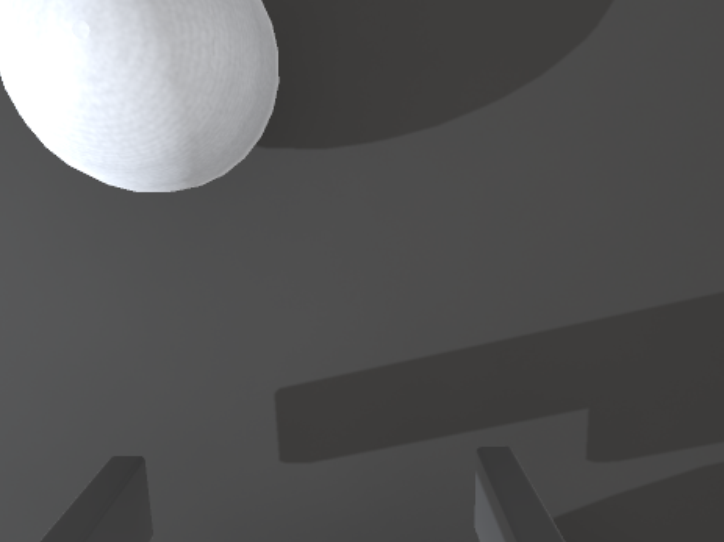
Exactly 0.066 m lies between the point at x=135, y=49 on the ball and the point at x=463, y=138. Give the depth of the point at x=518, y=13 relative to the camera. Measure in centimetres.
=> 10.5
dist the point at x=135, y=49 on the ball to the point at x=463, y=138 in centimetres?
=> 6.6
